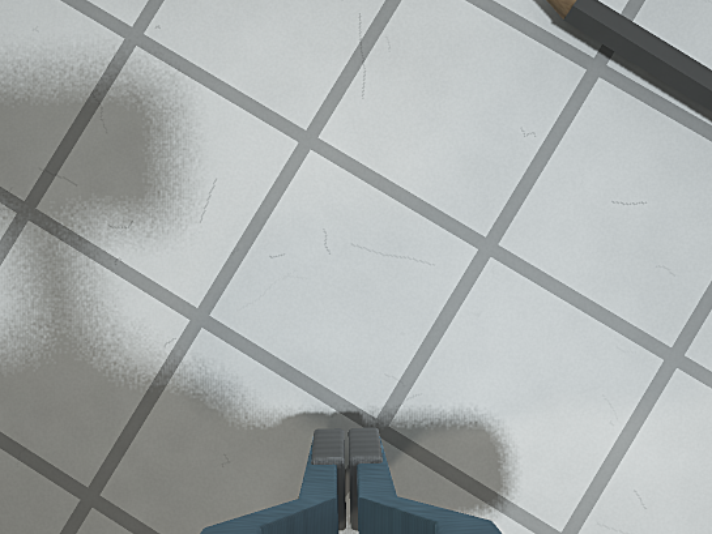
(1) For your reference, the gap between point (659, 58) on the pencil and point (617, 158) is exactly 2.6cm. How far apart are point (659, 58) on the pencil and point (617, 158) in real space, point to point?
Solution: 2.6cm
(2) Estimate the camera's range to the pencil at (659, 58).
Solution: 15.4cm
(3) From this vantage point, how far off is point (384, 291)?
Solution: 16.1cm
